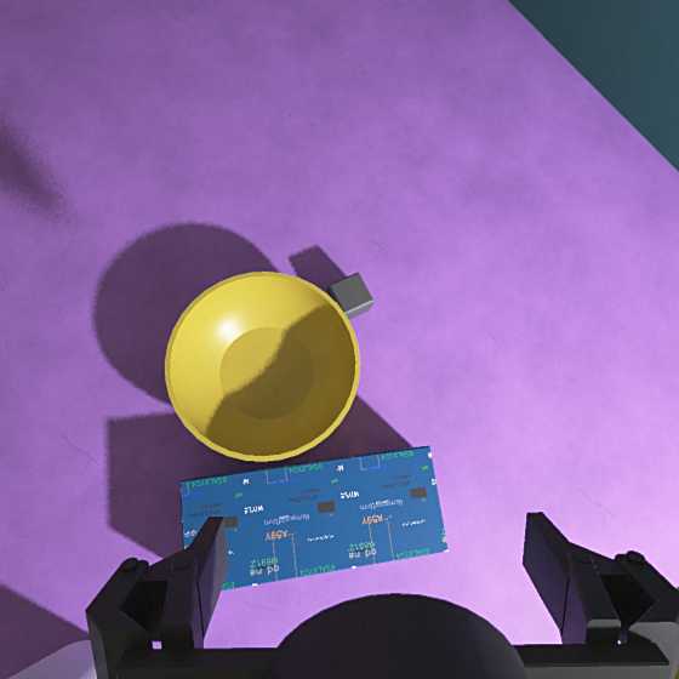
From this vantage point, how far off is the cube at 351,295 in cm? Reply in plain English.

Close to 31.3 cm.

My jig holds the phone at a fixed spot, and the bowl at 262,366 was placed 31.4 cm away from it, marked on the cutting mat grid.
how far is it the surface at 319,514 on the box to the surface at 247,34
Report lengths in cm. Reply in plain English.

38.1 cm

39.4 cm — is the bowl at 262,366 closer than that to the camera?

Yes.

